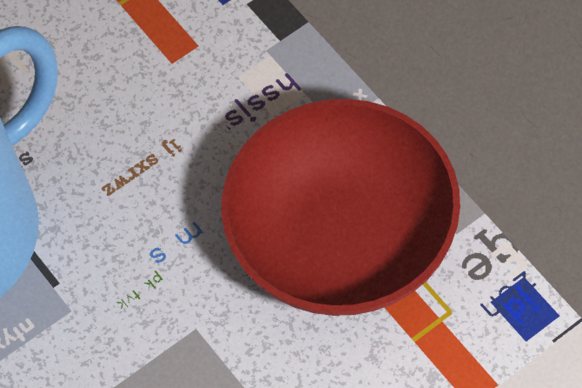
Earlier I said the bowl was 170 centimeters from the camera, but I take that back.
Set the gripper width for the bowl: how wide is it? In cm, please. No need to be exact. 10 centimeters
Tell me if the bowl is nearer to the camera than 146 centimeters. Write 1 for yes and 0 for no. 1
